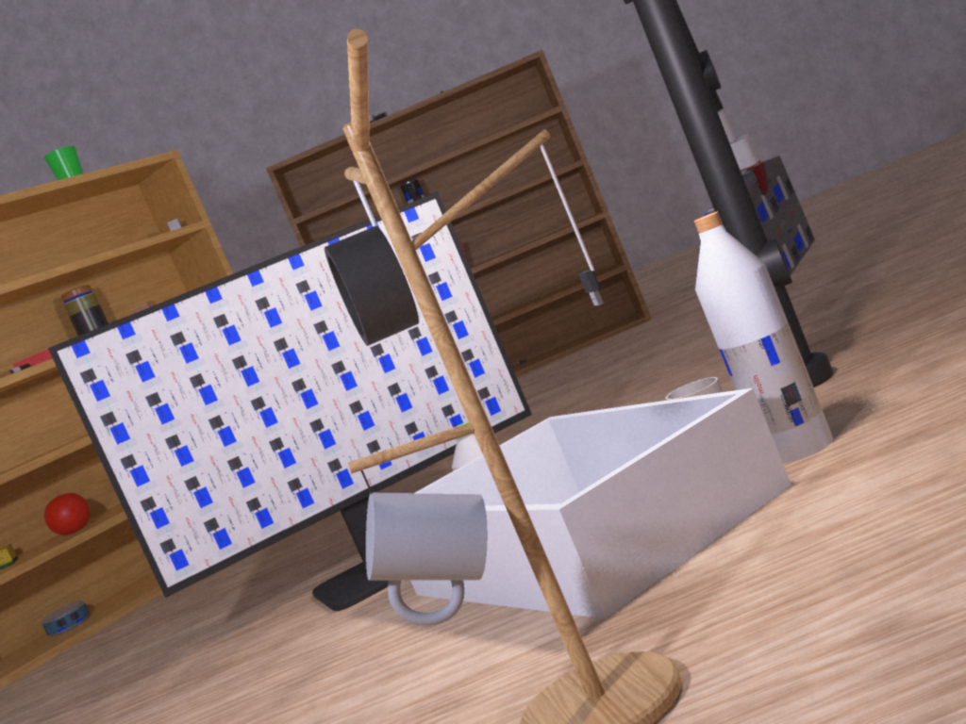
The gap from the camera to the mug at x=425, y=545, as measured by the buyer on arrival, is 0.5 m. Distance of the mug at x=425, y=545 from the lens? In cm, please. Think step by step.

Distance = 50.0 cm (as stated)
Answer: 50.0 cm
